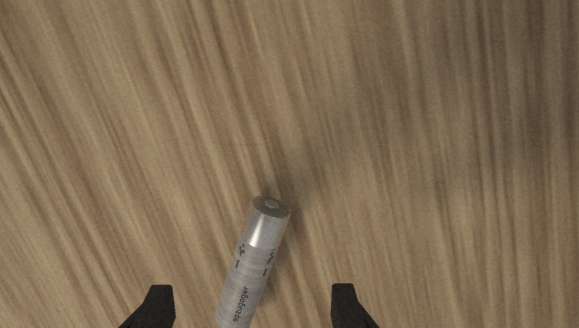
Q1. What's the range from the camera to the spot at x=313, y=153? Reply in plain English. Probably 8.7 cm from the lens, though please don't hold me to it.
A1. Close to 15.6 cm.

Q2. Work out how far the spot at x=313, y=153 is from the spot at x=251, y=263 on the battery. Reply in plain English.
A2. Looks like 5.4 cm.

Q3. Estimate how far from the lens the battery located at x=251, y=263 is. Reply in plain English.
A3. 15.5 cm from the camera.

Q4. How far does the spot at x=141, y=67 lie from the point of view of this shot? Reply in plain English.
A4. About 14.6 cm.

